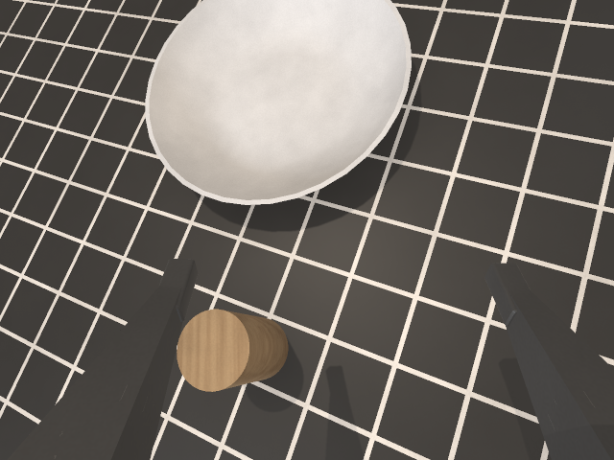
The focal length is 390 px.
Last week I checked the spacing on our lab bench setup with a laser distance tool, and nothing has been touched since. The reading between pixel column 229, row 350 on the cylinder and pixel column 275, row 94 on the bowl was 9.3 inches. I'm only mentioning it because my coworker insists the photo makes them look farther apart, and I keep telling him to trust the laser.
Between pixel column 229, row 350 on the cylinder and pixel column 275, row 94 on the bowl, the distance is 9.3 inches.
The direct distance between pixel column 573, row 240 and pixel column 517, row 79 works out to 5.4 inches.
